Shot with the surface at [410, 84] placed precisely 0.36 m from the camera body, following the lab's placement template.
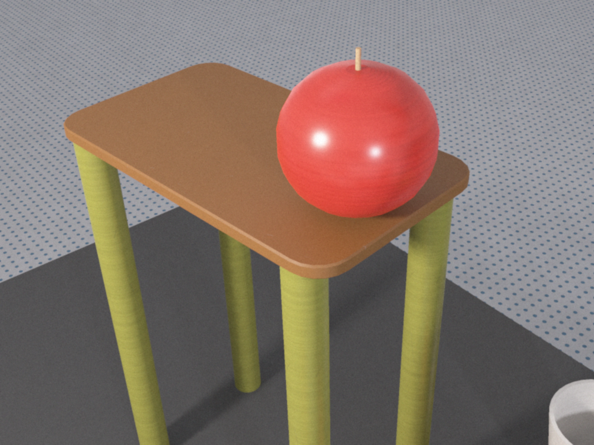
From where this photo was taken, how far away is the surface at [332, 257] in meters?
0.363 m

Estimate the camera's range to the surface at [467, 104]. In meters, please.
2.701 m

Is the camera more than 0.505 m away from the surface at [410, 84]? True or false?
False

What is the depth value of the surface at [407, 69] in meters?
2.958 m

